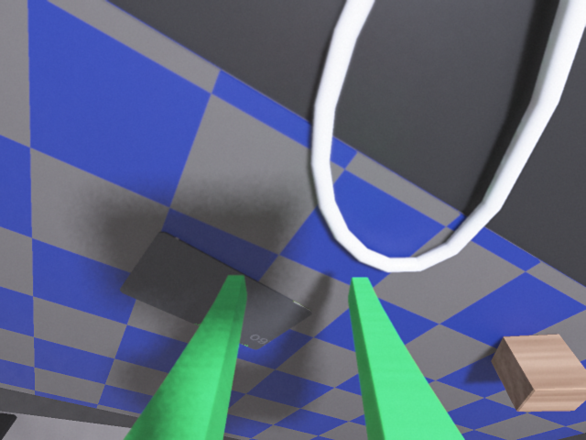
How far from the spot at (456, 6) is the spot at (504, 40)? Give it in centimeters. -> 1.7 cm
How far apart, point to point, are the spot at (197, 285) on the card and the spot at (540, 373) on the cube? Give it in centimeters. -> 17.4 cm
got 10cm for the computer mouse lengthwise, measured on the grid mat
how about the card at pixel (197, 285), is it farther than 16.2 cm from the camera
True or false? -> false
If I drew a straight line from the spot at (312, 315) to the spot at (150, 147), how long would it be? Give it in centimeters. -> 11.1 cm
